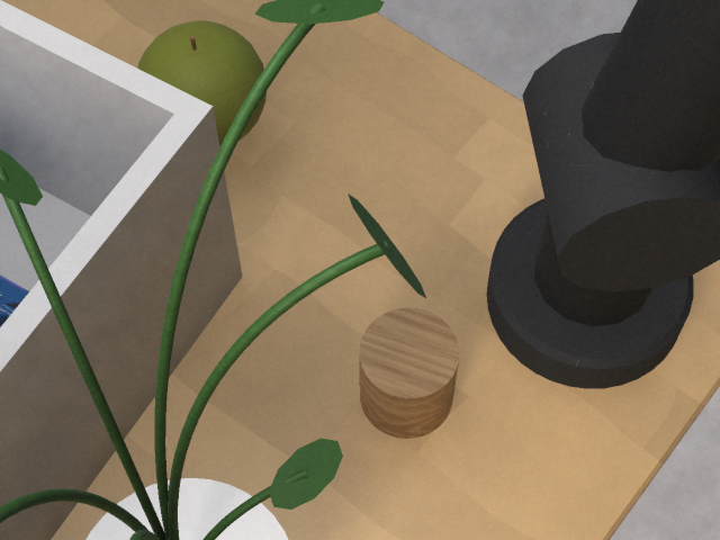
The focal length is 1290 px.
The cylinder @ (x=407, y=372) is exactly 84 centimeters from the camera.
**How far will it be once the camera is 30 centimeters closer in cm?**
54

